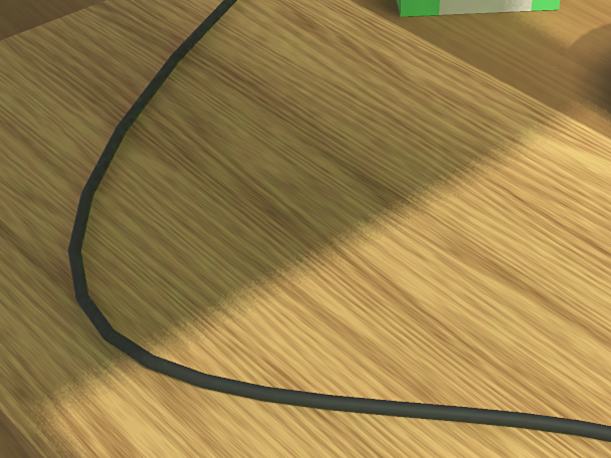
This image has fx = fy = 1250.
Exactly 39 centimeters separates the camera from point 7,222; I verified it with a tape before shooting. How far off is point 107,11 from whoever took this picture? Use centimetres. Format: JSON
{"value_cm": 49.5}
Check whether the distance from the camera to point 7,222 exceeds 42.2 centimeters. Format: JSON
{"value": false}
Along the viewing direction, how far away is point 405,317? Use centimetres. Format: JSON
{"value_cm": 35.3}
